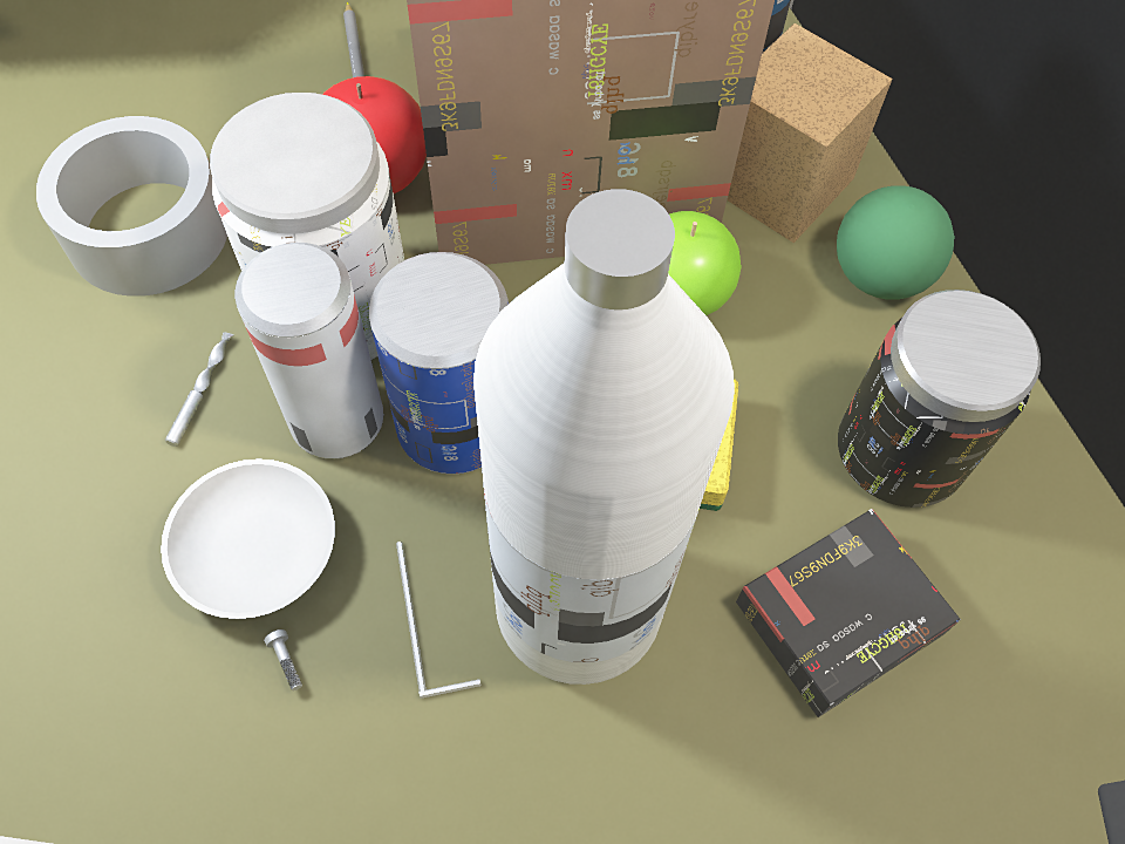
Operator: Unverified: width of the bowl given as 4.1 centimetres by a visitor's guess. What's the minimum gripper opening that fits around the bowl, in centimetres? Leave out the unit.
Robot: 8.8
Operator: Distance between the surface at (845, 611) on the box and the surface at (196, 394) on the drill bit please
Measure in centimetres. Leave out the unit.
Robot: 37.3
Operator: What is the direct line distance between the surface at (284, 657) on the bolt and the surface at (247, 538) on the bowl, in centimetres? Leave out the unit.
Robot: 7.1
